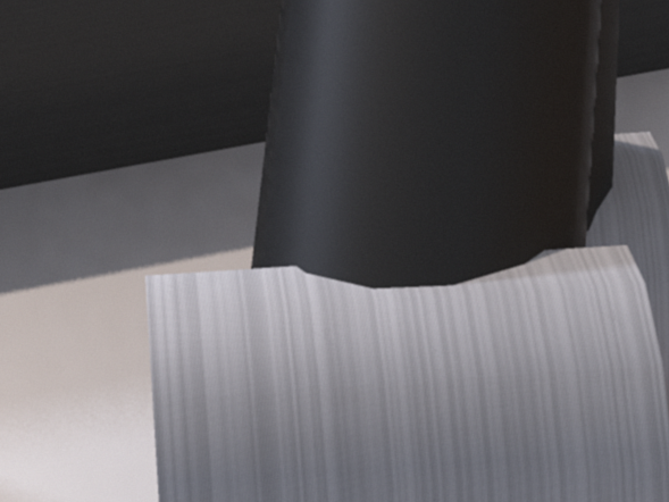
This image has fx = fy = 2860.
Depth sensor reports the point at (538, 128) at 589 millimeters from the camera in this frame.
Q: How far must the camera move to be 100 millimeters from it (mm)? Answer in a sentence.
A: That comes to 489 millimeters.
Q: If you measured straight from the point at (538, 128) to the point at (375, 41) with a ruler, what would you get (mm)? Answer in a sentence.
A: It comes to 38 millimeters.
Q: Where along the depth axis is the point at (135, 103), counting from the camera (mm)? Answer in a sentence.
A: The camera is 1069 millimeters from the point at (135, 103).
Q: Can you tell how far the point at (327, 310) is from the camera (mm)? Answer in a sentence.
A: The depth is 560 millimeters.
